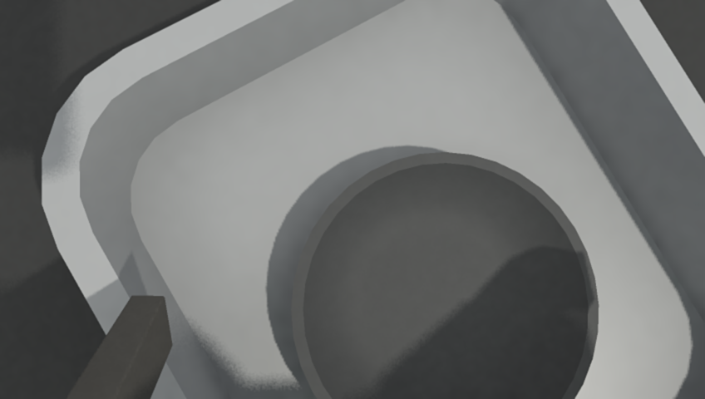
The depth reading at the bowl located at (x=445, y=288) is 6.2 in.
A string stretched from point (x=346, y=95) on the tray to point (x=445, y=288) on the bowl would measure 2.5 in.
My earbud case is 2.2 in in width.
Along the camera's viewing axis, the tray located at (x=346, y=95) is 6.5 in out.
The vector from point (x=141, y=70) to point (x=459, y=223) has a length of 3.7 in.
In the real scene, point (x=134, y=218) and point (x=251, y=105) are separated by 1.8 in, point to point.
